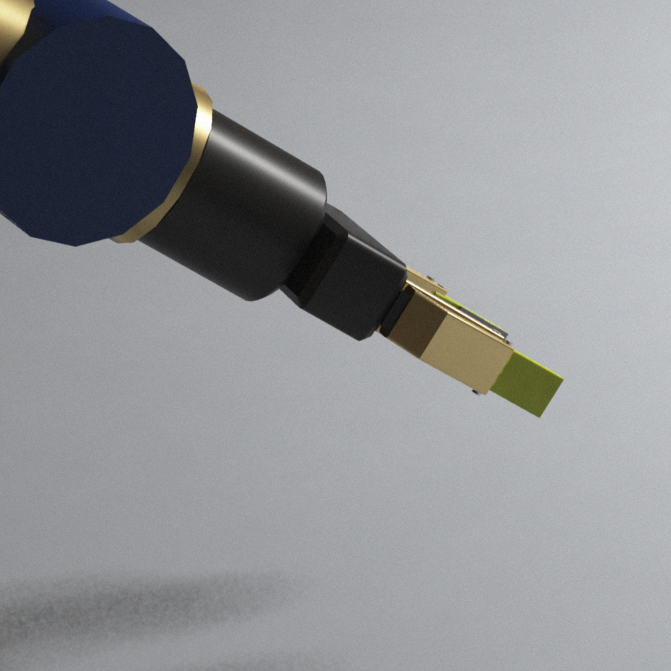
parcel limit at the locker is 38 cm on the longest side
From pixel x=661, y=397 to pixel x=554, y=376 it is 27 cm.
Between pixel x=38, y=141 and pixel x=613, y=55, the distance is 95 cm.
